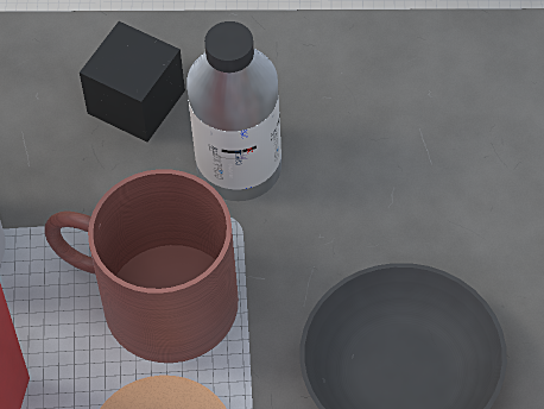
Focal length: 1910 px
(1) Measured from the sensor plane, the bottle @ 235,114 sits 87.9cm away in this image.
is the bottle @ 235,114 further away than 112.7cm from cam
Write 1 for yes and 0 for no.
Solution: 0
